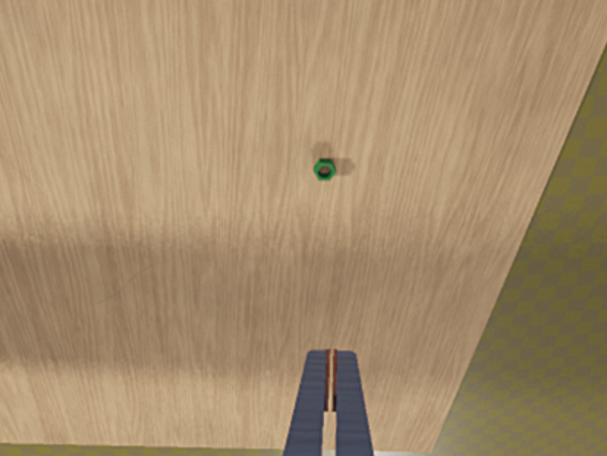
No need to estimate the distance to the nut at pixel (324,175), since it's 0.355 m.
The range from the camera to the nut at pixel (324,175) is 0.355 m.
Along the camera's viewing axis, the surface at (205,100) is 0.327 m out.
